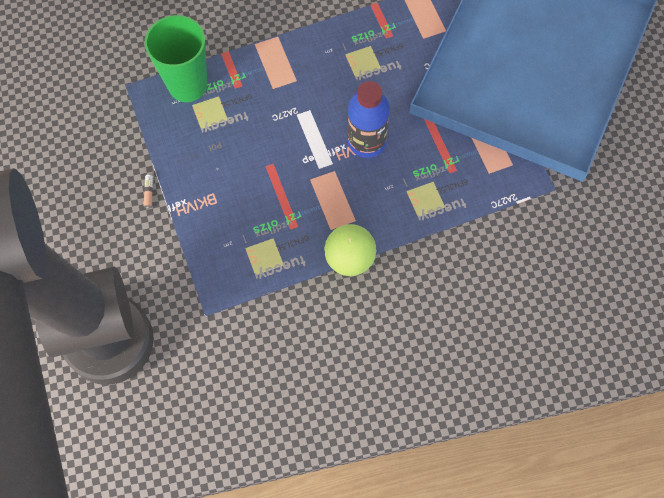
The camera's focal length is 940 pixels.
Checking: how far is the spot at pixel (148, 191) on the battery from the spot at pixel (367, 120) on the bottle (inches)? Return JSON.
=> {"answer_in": 11.8}
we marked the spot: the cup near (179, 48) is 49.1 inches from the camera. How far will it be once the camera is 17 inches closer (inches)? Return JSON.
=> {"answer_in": 32.1}
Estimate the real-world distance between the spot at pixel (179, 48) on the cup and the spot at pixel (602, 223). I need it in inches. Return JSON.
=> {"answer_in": 23.6}
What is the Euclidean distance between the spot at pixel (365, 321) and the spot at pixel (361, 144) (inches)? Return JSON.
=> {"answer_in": 9}
